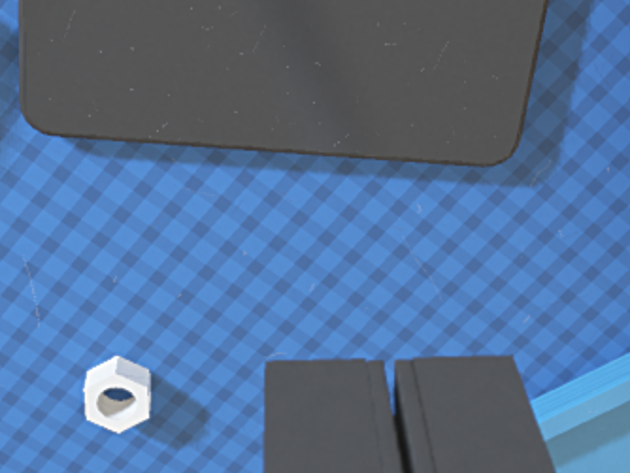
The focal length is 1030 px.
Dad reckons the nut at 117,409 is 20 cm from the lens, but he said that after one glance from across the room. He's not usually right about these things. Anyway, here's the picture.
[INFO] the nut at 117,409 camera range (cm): 33
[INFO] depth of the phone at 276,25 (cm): 28
